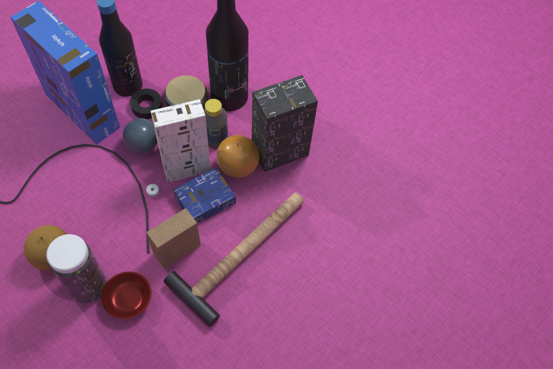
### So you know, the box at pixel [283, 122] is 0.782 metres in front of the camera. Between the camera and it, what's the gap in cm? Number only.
78.2

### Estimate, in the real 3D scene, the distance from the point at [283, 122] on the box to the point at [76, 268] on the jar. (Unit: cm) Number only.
30.3

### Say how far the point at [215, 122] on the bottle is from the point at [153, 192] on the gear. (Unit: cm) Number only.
12.7

